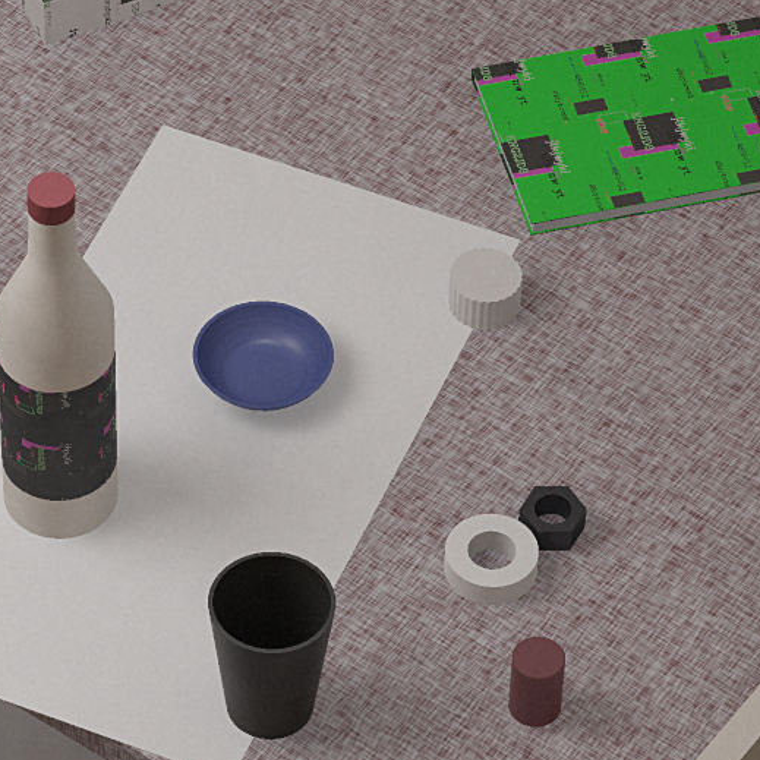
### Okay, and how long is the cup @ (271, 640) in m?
Approximately 0.12 m.

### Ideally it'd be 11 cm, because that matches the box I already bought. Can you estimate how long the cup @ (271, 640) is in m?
Approximately 0.12 m.

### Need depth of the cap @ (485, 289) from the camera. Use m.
Approximately 3.59 m.

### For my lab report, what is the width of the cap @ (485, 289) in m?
Approximately 0.05 m.

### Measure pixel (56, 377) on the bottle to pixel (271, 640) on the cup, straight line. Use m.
Approximately 0.22 m.

